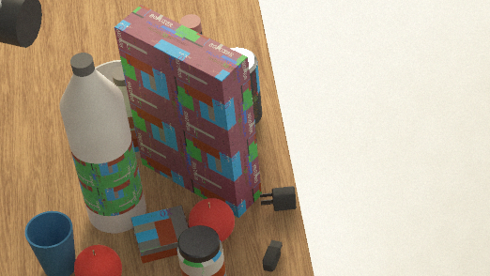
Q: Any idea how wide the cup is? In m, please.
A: 0.06 m
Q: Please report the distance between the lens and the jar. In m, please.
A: 1.77 m
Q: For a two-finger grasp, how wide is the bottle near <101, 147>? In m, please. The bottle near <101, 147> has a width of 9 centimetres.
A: 0.09 m
